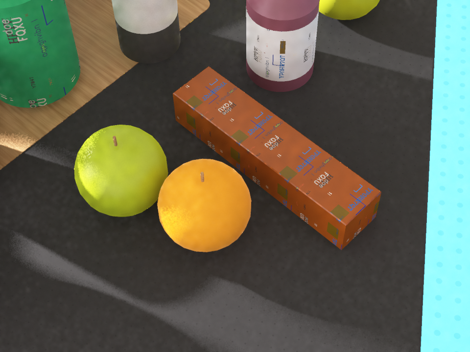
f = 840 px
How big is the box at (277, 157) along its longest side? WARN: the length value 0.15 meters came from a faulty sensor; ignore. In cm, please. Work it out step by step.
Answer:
Depth ≈ 71.9 cm
Edges: (186, 83), (366, 225)
Apparent span = √((366 − 186)² + (225 − 83)²) = 229 px
Real span = depth × apparent span ÷ focal length = 71.9 × 229 ÷ 840 = 19.6 cm
